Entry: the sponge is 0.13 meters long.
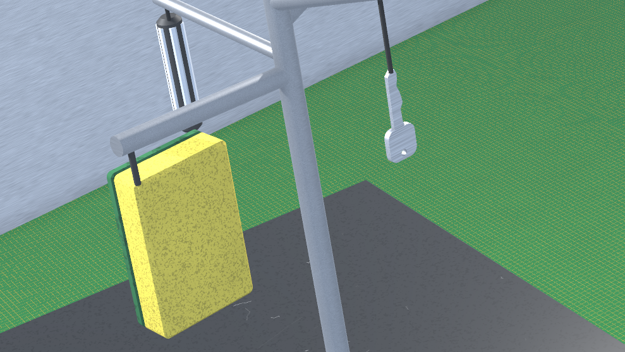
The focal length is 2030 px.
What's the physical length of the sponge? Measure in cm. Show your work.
Physical span = 13.0 cm (as stated)
So the length is 13.0 cm.
